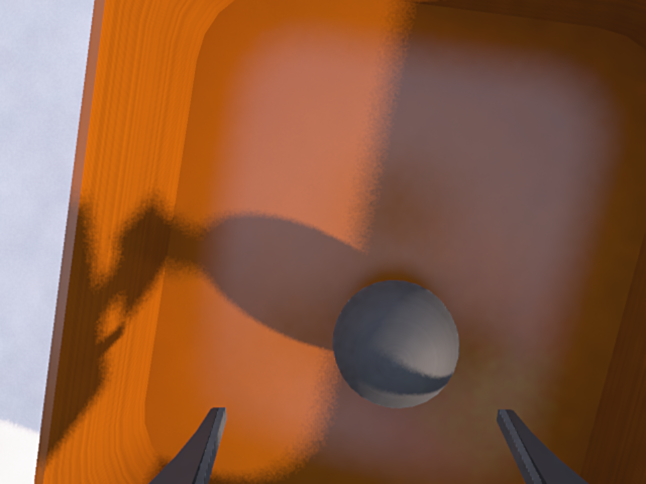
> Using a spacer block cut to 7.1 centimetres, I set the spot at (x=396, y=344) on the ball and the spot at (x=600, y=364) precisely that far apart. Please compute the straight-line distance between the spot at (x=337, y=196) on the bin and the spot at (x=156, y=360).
The spot at (x=337, y=196) on the bin and the spot at (x=156, y=360) are 8.4 centimetres apart.
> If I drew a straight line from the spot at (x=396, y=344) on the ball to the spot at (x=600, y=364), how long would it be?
In the real scene, the spot at (x=396, y=344) on the ball and the spot at (x=600, y=364) are separated by 7.1 centimetres, point to point.
